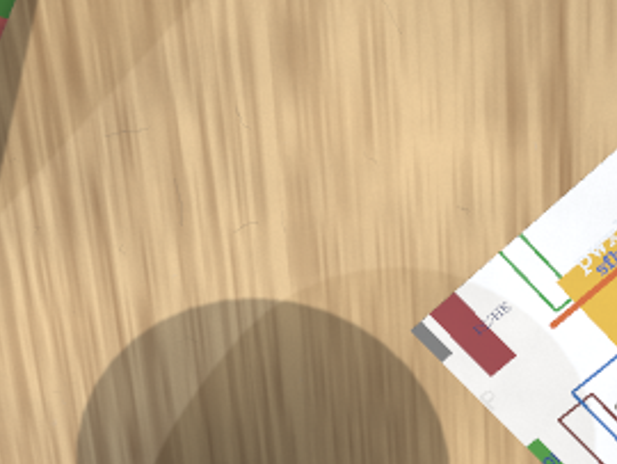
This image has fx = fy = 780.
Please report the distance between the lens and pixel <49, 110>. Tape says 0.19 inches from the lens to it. I think there's been a mix-up: it looks like 9 inches, not 0.19 inches.
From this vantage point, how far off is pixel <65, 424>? 10 inches
